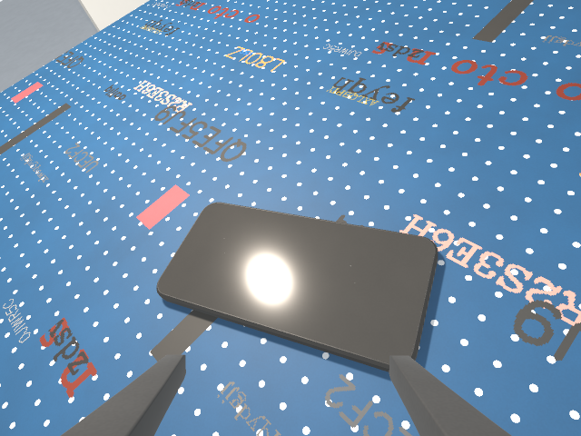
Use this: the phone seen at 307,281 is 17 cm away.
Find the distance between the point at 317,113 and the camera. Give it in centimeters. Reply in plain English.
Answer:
The camera is 25 cm from the point at 317,113.
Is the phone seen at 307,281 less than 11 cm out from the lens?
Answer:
Nope.
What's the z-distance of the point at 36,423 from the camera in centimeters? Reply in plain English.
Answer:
The camera is 17 cm from the point at 36,423.
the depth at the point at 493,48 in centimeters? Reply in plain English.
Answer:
That's 25 cm.
